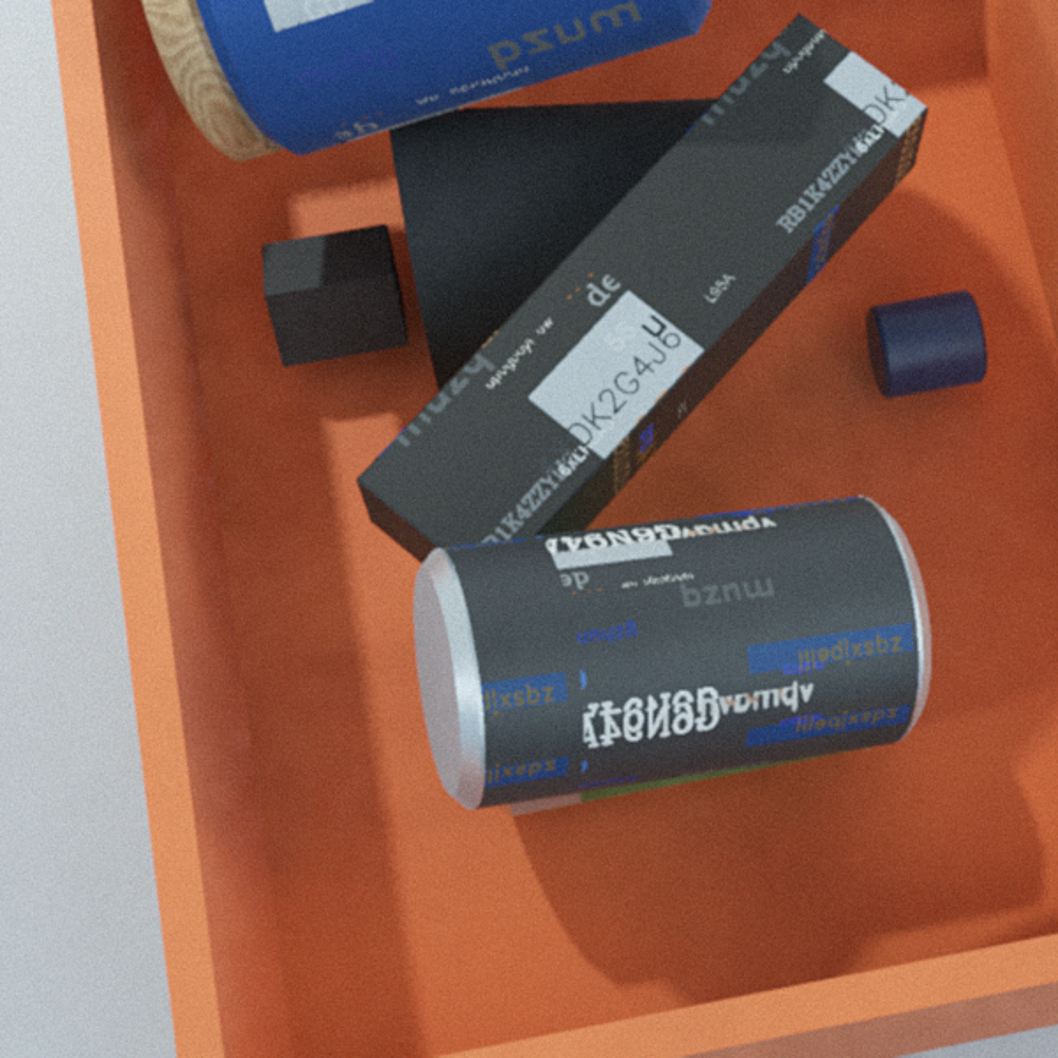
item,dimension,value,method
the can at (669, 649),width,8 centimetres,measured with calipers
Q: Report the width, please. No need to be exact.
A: 8 centimetres
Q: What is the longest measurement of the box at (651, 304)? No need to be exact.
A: 24 centimetres
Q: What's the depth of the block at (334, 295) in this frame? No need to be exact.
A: 90 centimetres
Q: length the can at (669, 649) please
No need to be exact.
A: 16 centimetres
